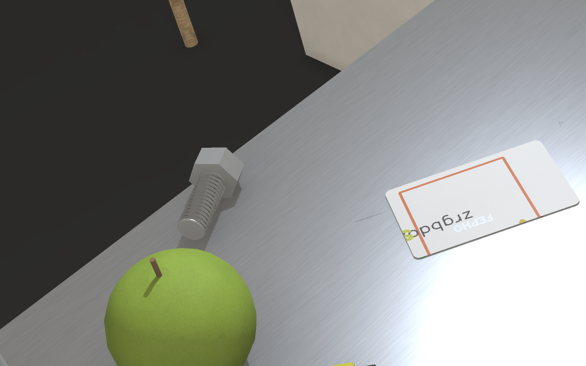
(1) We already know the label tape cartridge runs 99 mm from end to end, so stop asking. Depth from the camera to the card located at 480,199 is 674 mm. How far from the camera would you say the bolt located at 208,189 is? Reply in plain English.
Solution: Measured from the camera, the bolt located at 208,189 is 706 mm away.
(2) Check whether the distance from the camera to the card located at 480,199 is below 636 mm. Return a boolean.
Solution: False
